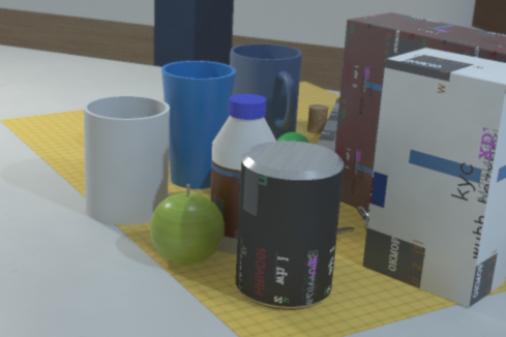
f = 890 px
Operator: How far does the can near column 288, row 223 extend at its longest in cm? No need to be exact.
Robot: about 12 centimeters
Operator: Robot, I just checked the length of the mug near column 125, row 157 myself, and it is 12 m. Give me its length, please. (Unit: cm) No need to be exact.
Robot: That 12 m doesn't fit this picture. I'd estimate 12 centimeters.
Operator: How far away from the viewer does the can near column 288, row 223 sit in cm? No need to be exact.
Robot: about 63 centimeters
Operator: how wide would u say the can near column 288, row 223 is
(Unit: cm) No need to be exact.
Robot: about 7 centimeters
